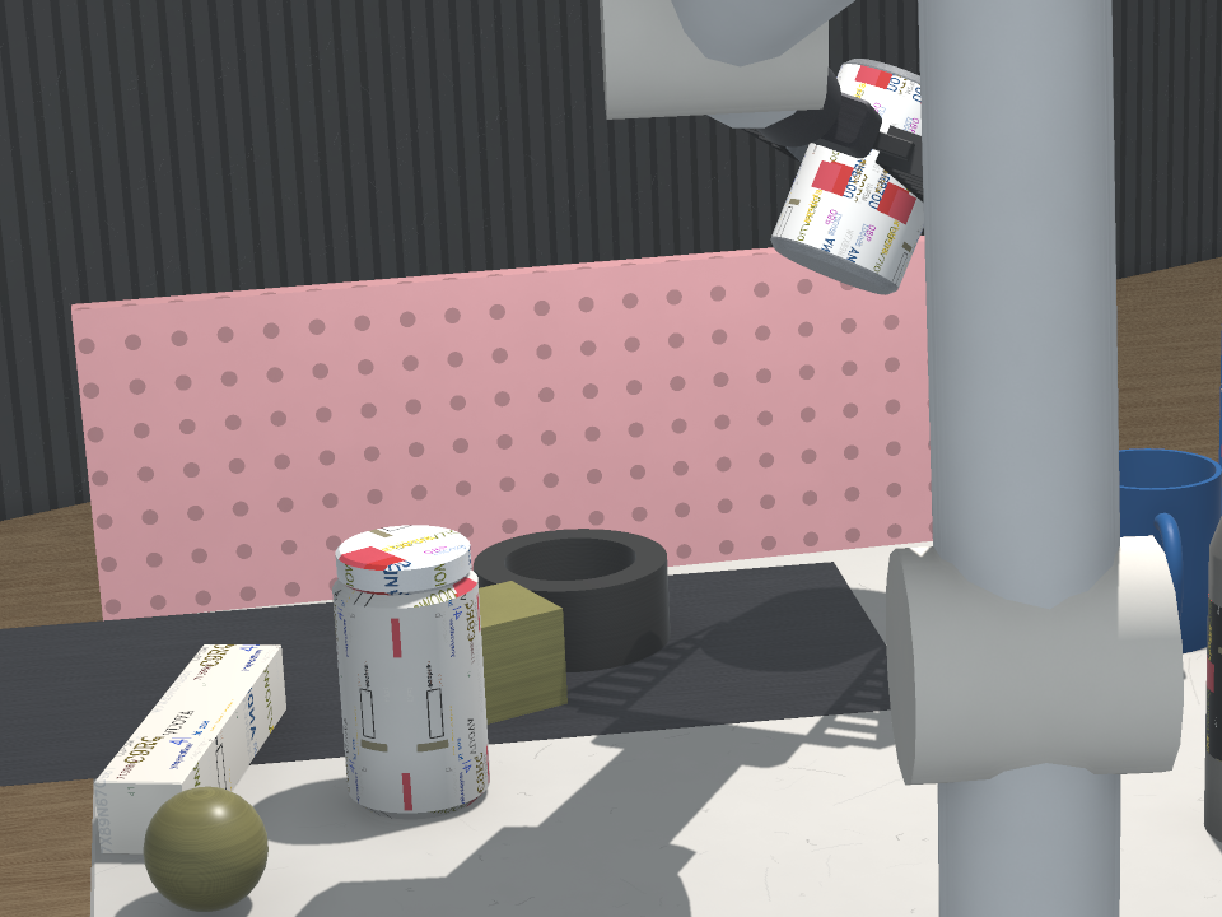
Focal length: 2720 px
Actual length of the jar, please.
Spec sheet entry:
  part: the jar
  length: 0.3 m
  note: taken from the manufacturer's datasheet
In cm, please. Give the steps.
Real size = 30.0 cm, as given
There's nothing to calculate: the length is 30.0 cm.
